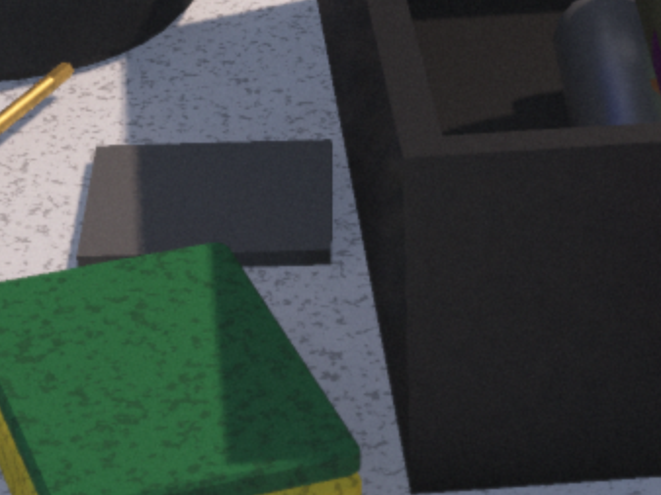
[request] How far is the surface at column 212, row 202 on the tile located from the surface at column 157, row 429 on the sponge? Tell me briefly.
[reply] Looks like 13.9 centimetres.
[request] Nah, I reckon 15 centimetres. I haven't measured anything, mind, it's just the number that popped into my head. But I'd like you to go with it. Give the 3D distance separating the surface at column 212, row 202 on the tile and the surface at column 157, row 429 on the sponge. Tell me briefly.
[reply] approx 13.9 centimetres
